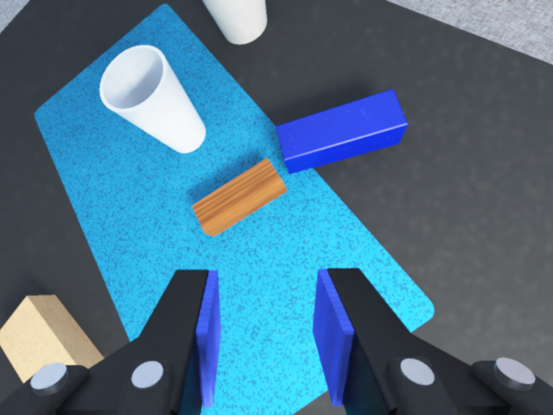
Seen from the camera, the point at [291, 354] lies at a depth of 255 millimeters.
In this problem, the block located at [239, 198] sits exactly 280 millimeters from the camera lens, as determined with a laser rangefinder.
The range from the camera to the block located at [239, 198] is 280 millimeters.
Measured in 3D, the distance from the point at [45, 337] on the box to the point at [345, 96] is 397 millimeters.
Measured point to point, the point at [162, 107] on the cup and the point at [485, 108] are 296 millimeters apart.
